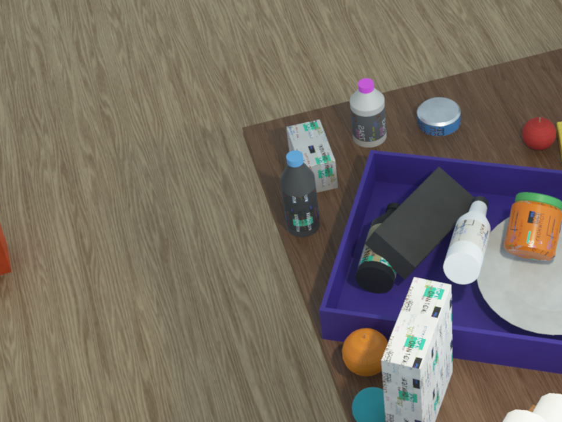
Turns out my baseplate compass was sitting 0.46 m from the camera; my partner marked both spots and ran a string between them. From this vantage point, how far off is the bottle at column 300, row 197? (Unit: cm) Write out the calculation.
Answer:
Actual span ~ 6.2 cm
Edge pixels: (282, 196), (316, 191)
Apparent span = sqrt((316 - 282)**2 + (196 - 191)**2) = 34 px
Focal length ~ 1340 px
Depth = focal length * actual span / apparent span = 1340 * 6.2 / 34 = 244.4 cm
